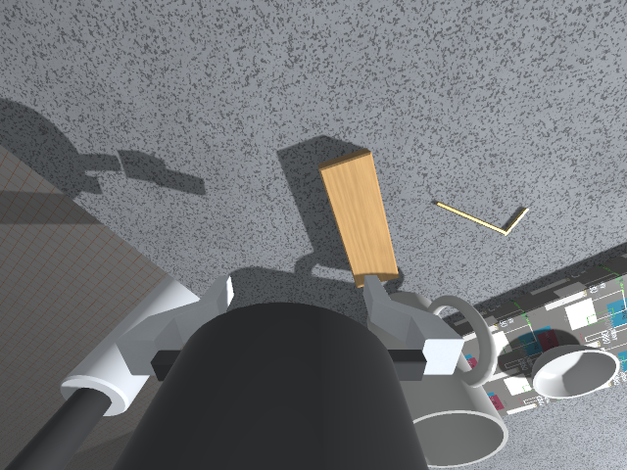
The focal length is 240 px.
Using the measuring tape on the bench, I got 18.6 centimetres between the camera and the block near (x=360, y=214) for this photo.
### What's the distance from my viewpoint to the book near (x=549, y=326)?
The depth is 24 centimetres.

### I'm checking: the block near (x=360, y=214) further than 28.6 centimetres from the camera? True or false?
false

